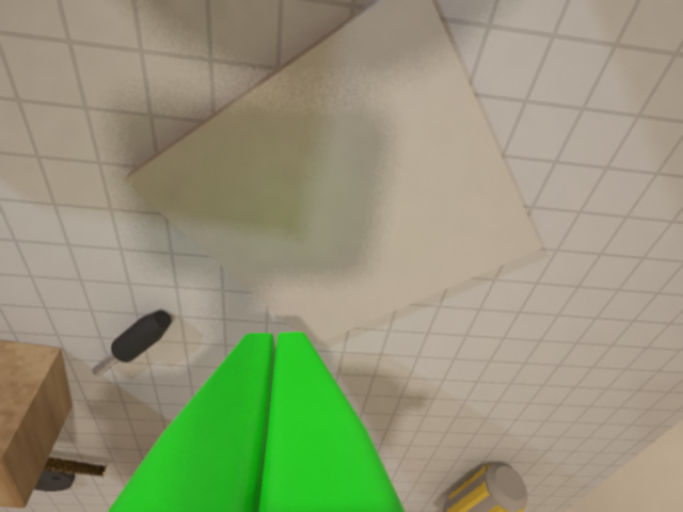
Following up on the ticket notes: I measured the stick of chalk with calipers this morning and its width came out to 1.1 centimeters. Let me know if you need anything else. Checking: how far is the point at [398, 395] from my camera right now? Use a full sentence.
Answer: Measured from the camera, the point at [398, 395] is 18 centimeters away.
